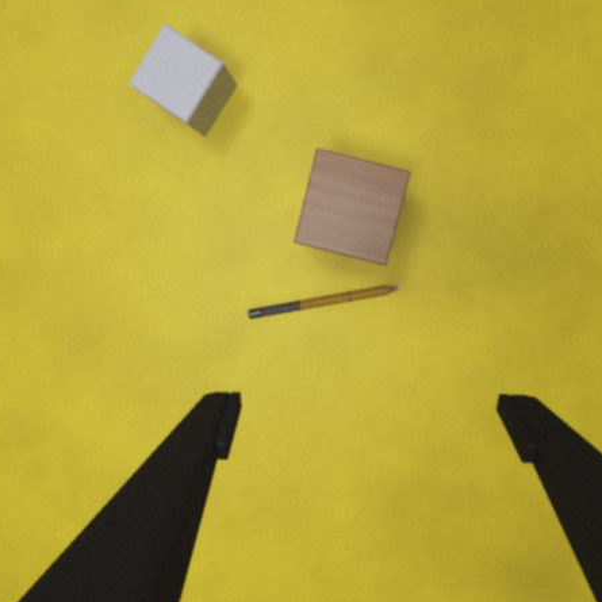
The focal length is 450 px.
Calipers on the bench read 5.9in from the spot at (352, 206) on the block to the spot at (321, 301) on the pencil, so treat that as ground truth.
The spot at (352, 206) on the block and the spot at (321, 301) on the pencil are 5.9in apart.
